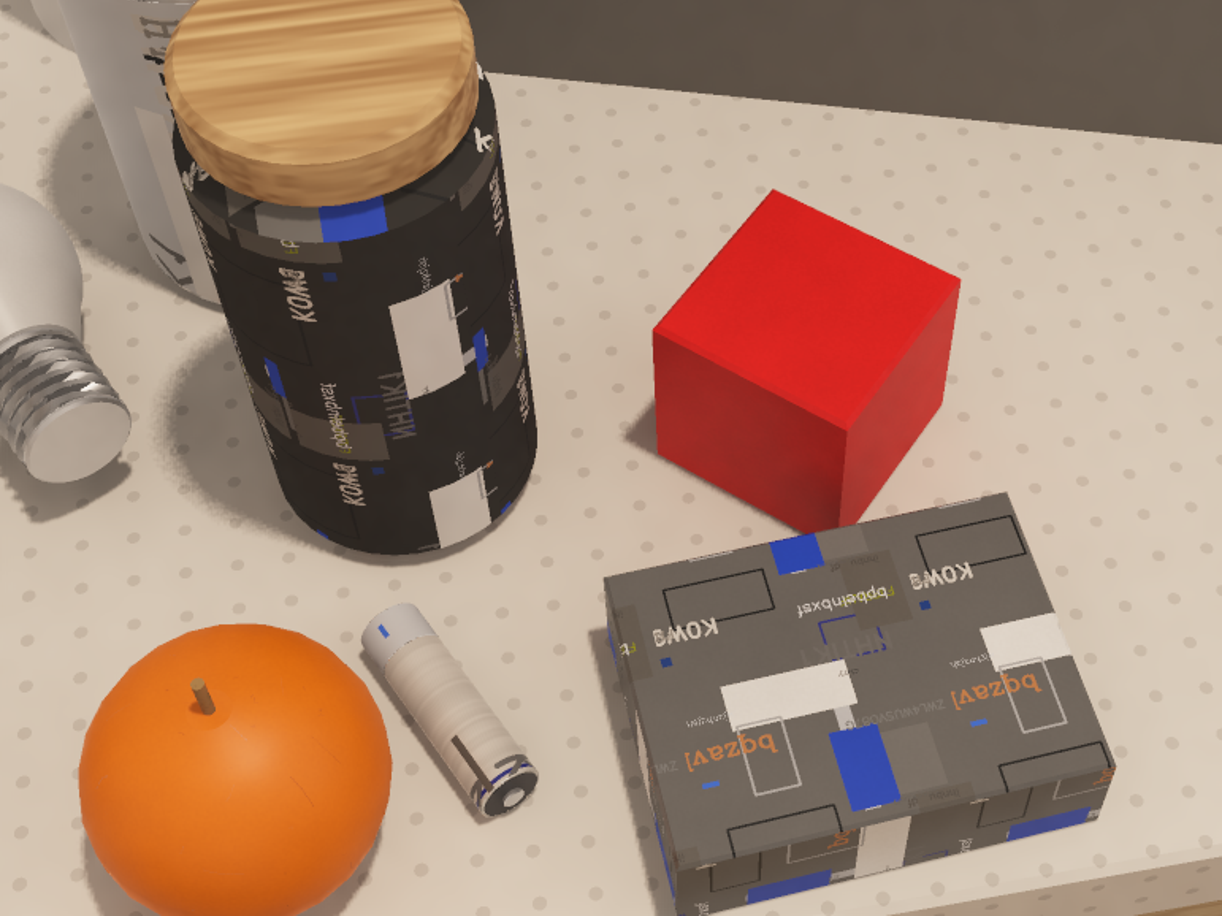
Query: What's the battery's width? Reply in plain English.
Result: The physical width of the battery comes out to 0.014m.
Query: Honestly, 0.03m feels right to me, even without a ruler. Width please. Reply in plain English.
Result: The battery measures 0.014m across.
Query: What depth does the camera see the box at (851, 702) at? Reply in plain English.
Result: Seen from the camera, the box at (851, 702) lies at a depth of 0.403m.
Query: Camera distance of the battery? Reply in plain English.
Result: The z-distance from the camera to the battery is 0.415m.
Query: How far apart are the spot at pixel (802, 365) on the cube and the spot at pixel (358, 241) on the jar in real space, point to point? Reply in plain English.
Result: The segment joining the spot at pixel (802, 365) on the cube and the spot at pixel (358, 241) on the jar has a length of 0.107m.
